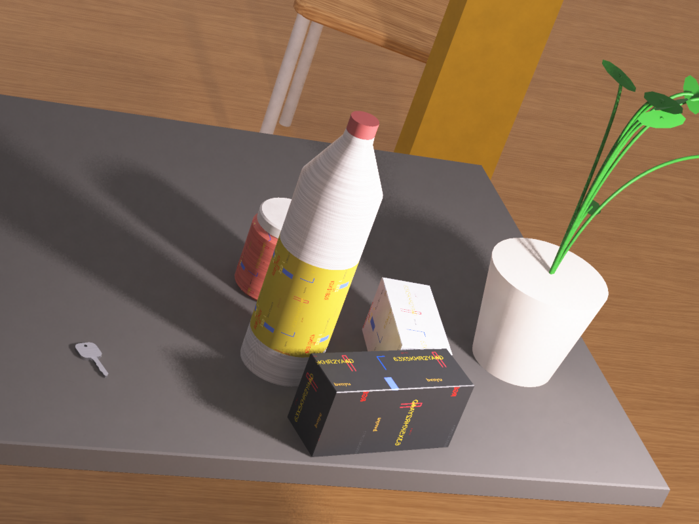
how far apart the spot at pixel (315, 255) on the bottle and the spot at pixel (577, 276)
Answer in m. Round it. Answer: I'd say 0.4 meters.
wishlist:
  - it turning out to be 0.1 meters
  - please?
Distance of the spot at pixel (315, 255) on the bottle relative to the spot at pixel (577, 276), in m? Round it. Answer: I get 0.4 meters.
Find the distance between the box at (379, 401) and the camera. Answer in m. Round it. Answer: It's 1.8 meters away.
